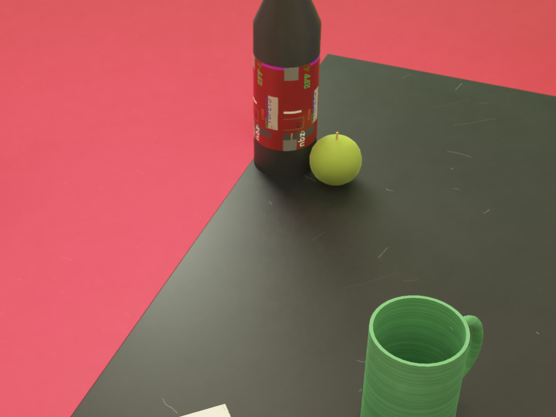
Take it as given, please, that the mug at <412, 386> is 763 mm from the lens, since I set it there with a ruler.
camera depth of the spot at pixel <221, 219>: 1077 mm.
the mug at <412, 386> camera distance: 763 mm.
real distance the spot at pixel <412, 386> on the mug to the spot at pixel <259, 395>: 168 mm.
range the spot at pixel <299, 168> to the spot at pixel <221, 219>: 123 mm.
